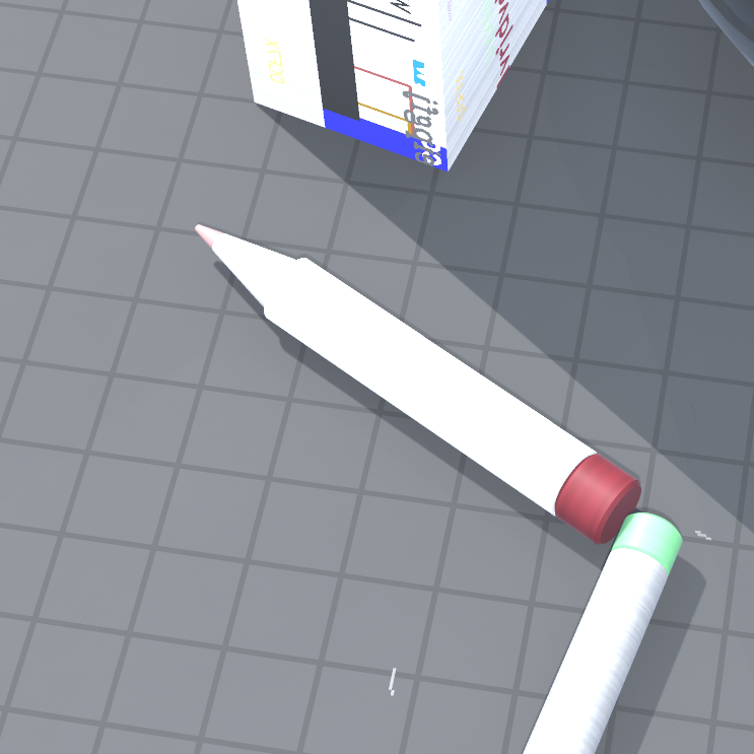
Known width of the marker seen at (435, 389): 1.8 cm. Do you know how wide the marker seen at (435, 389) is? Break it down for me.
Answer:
Physical size = 1.8 cm (given)
No estimate is needed, so the answer is 1.8 cm.
